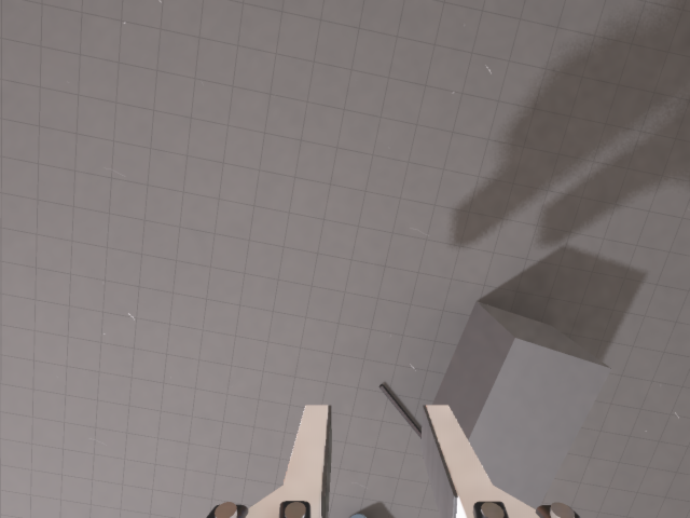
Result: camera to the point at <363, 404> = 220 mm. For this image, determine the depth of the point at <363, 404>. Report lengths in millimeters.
220 mm
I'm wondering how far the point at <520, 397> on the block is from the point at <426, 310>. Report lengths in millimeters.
63 mm
